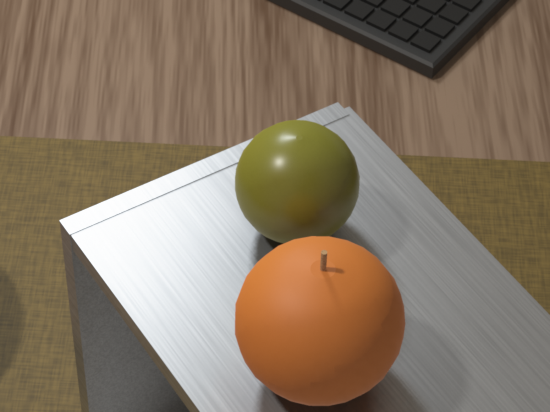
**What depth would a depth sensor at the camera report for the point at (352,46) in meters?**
Approximately 1.14 m.

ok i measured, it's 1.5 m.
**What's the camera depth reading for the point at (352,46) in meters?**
Depth: 1.5 m.

